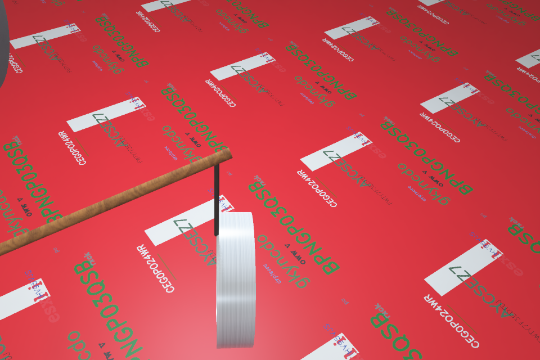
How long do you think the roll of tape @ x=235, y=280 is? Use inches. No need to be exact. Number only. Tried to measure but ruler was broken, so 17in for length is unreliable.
3
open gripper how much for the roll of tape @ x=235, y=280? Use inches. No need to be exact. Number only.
1
